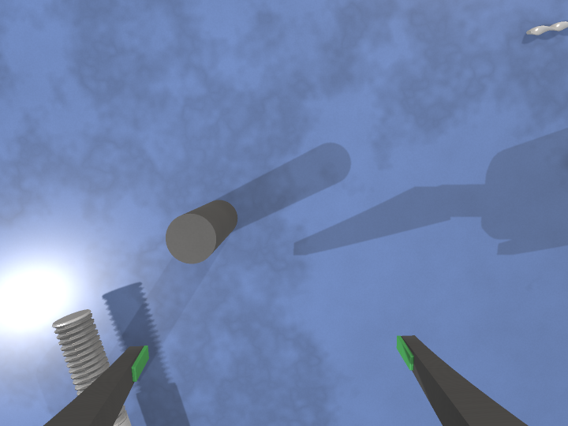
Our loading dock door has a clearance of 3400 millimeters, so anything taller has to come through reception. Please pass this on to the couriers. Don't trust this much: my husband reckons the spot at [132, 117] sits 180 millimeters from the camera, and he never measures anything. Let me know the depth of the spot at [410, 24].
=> 226 millimeters.
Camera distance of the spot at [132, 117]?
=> 234 millimeters.
